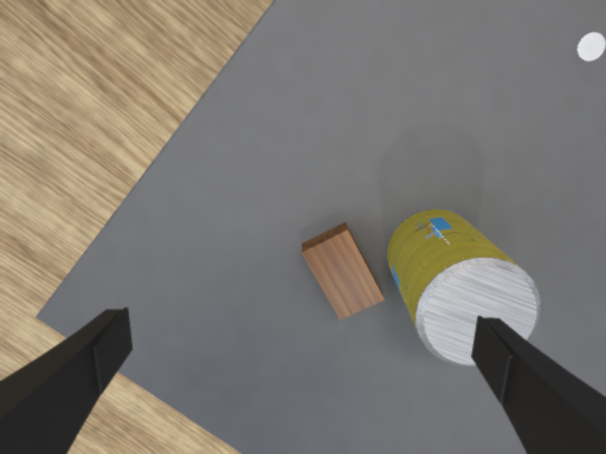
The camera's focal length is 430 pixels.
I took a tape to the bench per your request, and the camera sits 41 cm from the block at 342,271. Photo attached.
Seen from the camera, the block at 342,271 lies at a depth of 41 cm.
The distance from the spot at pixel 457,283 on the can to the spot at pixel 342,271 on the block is 13.3 cm.
